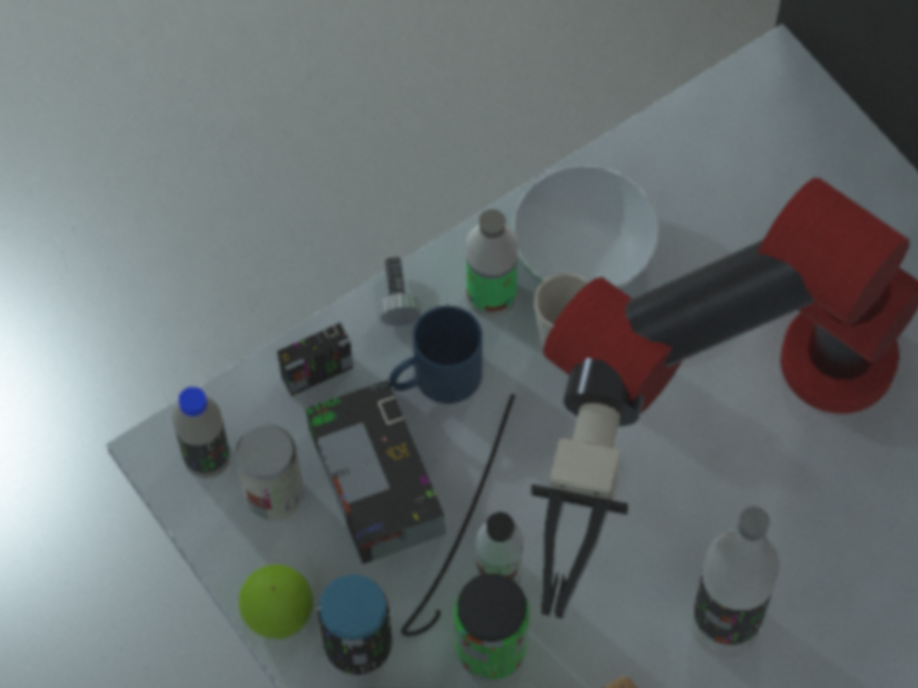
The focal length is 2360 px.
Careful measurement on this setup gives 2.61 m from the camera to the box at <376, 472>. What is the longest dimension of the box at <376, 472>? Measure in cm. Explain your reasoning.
Depth = 261.0 cm (your figure)
Edge pixels: (346, 396), (406, 546)
Size in pixels = √((406 - 346)² + (546 - 396)²) = 162 px
Physical size = depth · size in pixels / focal length = 261.0 · 162 / 2360 = 17.9 cm
